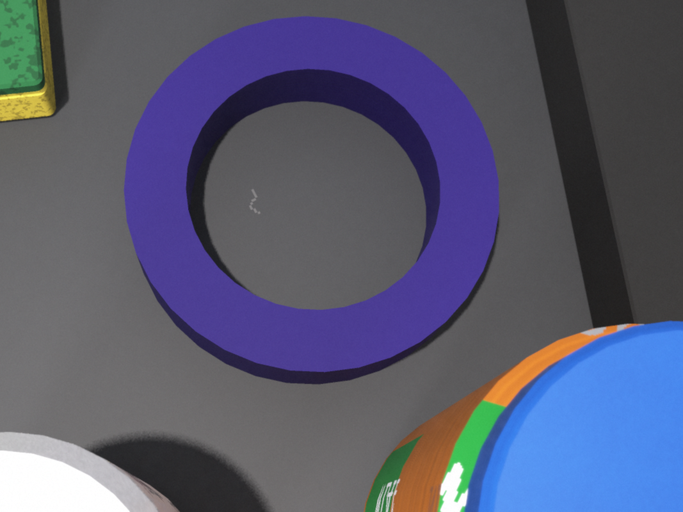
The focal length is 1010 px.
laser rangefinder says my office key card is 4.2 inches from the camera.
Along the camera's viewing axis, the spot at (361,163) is 13 inches out.
